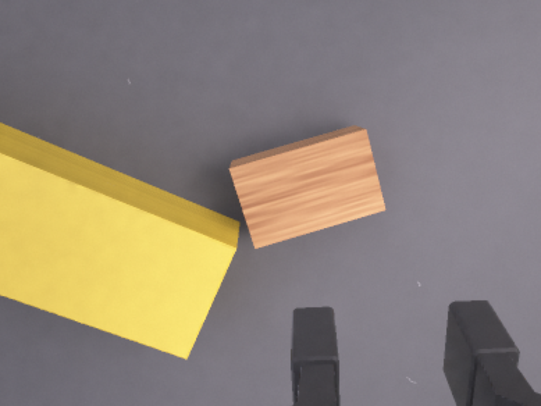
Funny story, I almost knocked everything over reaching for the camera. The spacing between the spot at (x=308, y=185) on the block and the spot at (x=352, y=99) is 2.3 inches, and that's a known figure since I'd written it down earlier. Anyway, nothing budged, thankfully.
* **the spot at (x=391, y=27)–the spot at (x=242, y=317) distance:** 7.2 inches
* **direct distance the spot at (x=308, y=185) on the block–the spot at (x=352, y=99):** 2.3 inches
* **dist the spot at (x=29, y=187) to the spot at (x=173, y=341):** 3.7 inches
